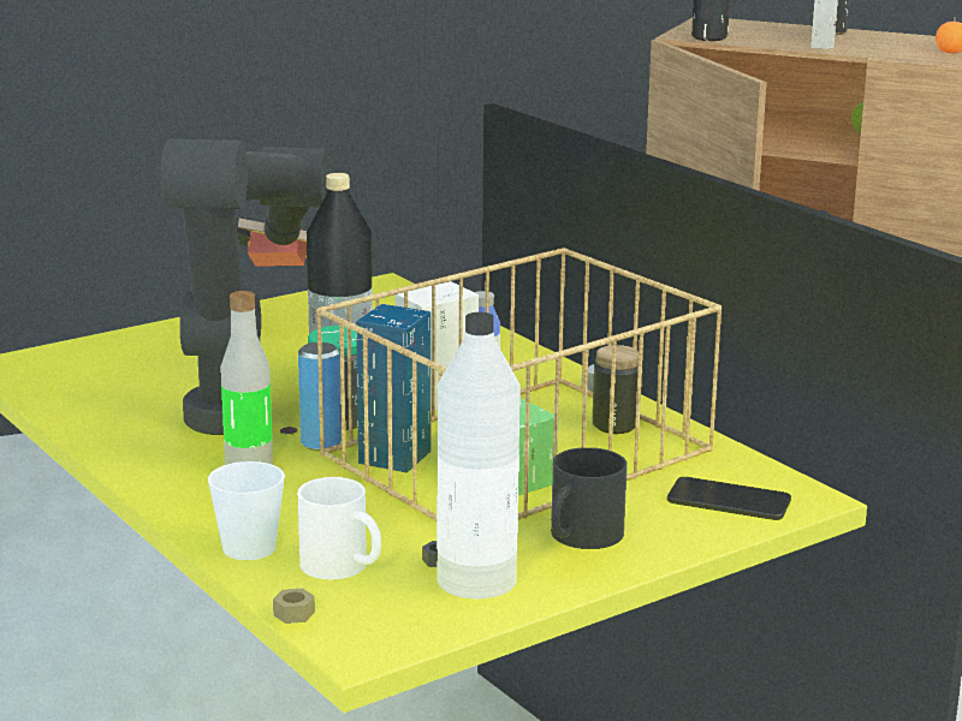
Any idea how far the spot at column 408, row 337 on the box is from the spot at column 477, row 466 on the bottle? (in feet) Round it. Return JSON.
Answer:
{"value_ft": 1}
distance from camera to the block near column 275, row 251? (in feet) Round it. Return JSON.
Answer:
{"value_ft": 9}
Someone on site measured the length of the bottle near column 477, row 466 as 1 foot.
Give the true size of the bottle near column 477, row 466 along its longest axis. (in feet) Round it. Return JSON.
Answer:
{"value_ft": 1}
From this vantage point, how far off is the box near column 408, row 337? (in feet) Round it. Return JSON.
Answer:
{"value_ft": 7}
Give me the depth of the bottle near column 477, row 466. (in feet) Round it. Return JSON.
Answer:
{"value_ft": 6}
